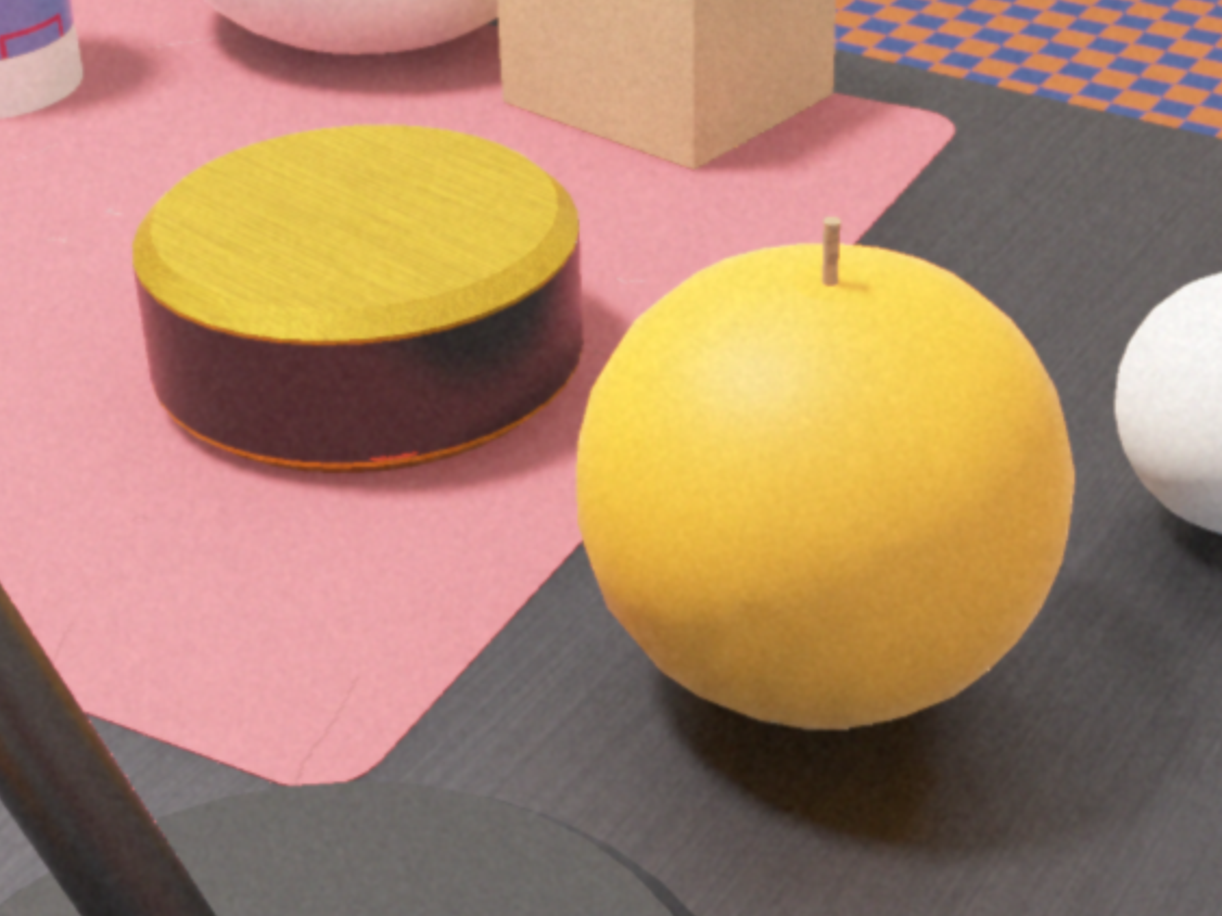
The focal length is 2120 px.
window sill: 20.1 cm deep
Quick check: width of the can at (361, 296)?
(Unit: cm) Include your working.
Distance from the camera: about 39.5 cm
Edges: (139, 310), (579, 288)
Size in the image = sqrt((579 - 139)^2 + (310 - 288)^2) = 441 px
Real size = distance from the camera * size in the image / focal length = 39.5 * 441 / 2120 = 8.2 cm
